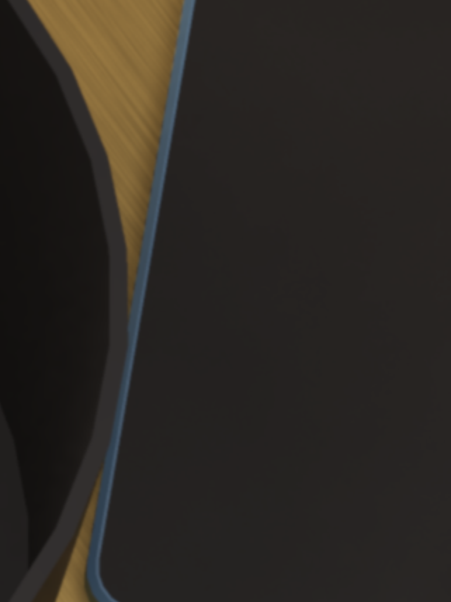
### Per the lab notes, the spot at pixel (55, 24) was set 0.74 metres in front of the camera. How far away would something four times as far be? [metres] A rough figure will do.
2.96 metres.

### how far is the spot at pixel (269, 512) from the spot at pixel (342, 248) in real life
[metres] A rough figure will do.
Approximately 0.06 metres.

